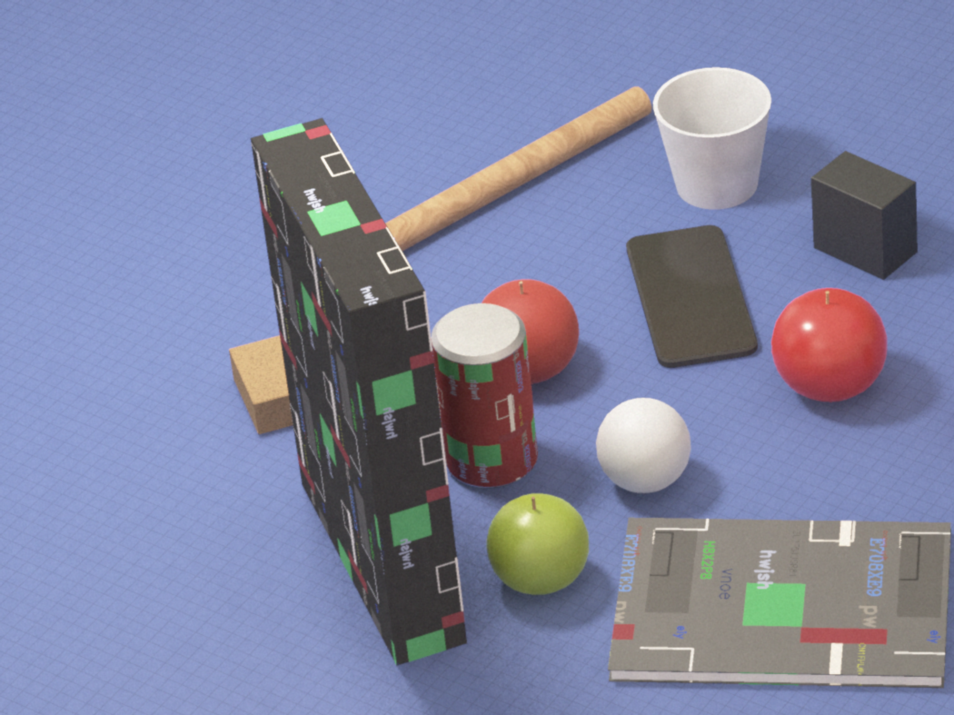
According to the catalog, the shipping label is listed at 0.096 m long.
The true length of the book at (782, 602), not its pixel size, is 0.22 m.
